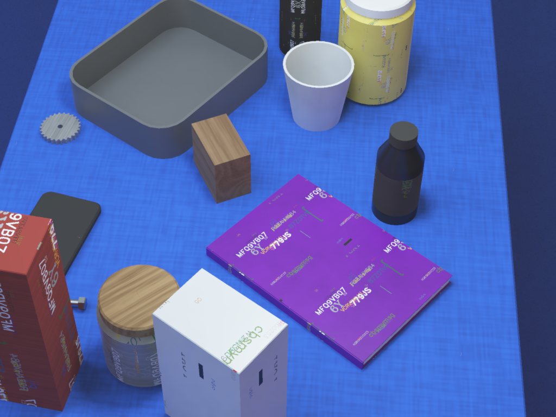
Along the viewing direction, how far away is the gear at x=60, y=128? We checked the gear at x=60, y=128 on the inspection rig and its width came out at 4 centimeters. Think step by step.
True size = 4.0 cm, as given
Endpoints: (39, 128), (81, 128)
Size in pixels = 81 - 39 = 42 px
Focal length ≈ 1090 px
Distance = focal length · true size / size in pixels = 1090 · 4.0 / 42 = 103.8 cm
